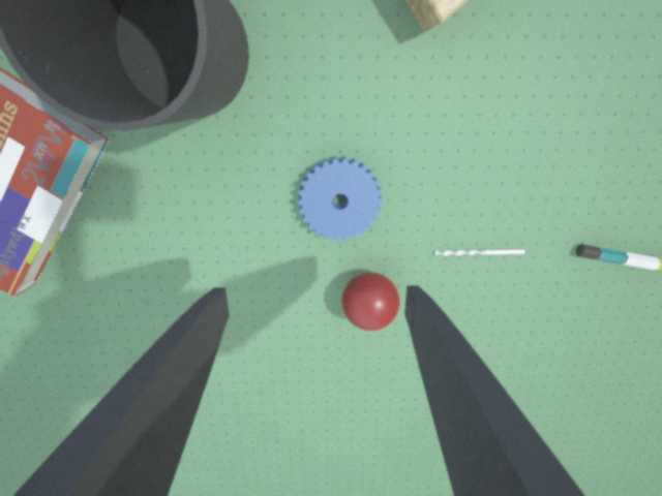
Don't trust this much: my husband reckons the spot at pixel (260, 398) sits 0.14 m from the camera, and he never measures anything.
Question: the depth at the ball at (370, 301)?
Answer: 0.237 m

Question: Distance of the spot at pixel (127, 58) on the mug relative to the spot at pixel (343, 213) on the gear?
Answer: 0.151 m

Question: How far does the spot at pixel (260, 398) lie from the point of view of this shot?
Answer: 0.311 m

